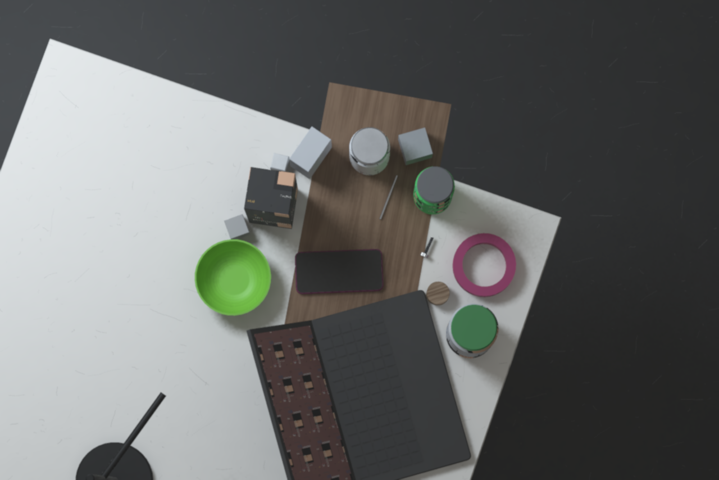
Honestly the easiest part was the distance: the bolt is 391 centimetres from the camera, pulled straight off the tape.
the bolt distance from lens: 391 centimetres
